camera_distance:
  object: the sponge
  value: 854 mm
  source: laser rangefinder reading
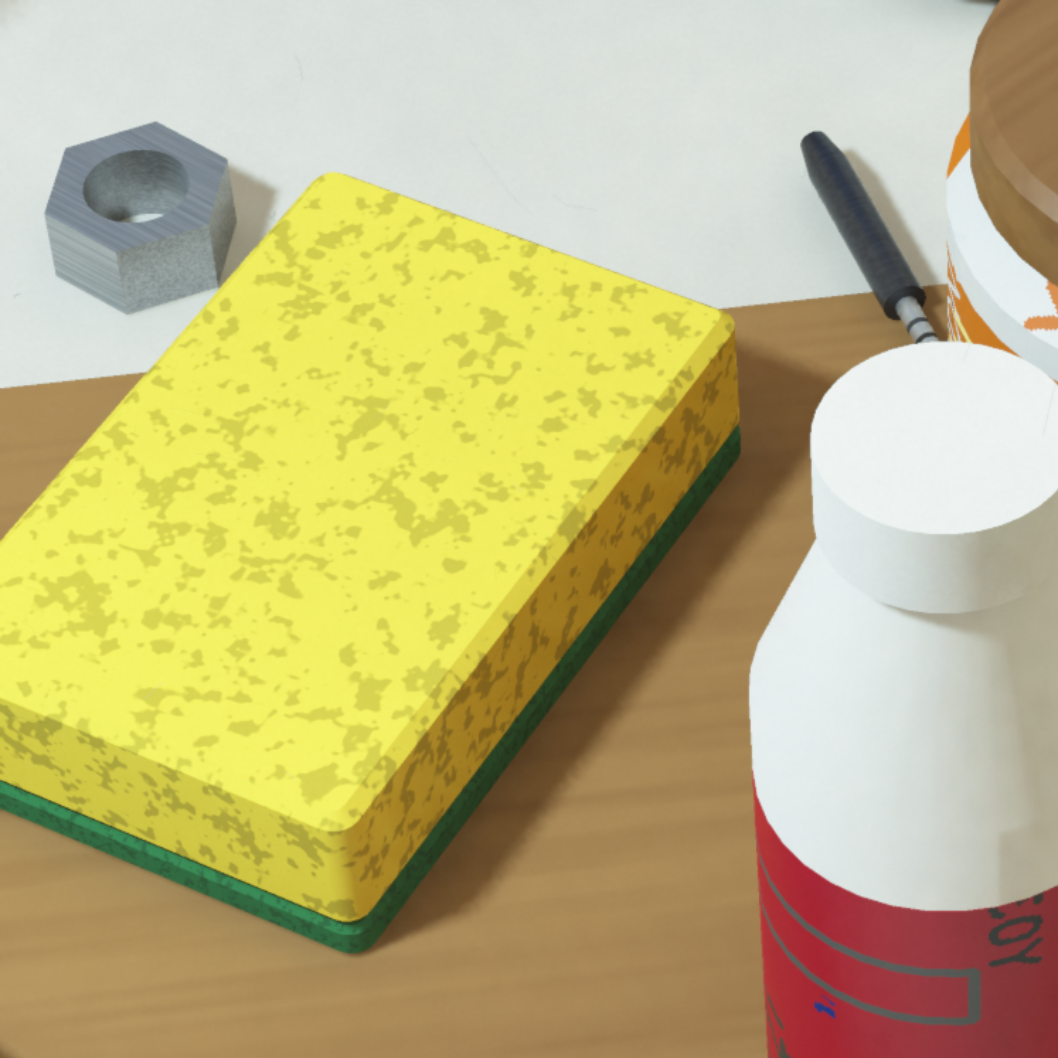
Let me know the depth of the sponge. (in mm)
854 mm

